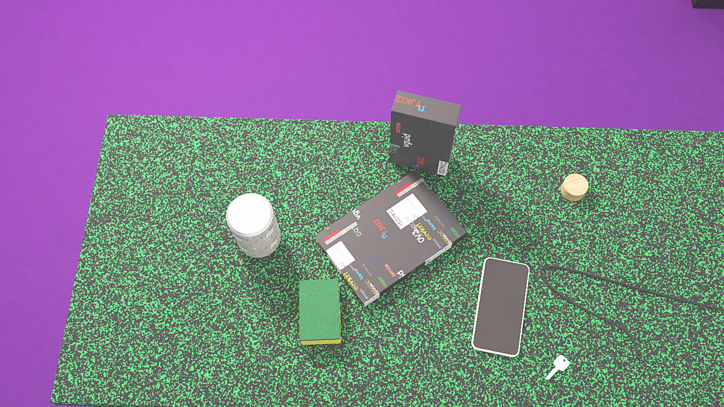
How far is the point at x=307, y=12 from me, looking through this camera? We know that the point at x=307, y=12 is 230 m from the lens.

That 230 m doesn't fit this picture. I'd estimate 228.3 centimetres.

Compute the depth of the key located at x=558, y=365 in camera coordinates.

114.6 centimetres.

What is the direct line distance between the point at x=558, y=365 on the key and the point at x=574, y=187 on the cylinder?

30.4 centimetres.

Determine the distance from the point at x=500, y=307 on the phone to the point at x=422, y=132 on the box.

31 centimetres.

